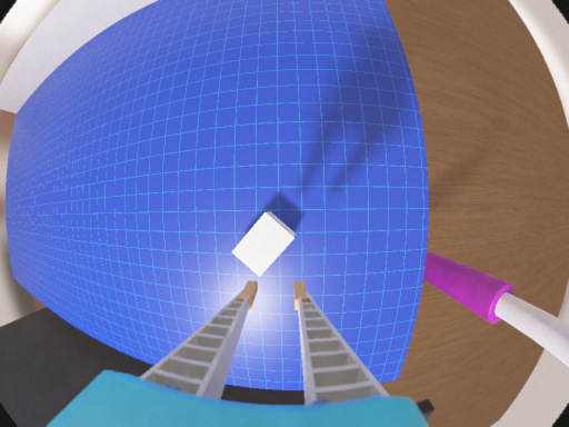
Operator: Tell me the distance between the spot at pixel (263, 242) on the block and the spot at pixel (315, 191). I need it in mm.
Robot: 94
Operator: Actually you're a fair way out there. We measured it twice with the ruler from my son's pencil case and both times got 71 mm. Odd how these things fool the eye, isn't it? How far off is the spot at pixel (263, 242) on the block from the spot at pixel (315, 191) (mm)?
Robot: 71
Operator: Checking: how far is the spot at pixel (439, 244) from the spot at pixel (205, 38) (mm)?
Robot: 1163
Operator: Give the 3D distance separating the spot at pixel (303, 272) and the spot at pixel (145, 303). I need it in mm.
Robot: 218
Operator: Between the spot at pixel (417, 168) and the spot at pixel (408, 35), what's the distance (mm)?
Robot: 1339
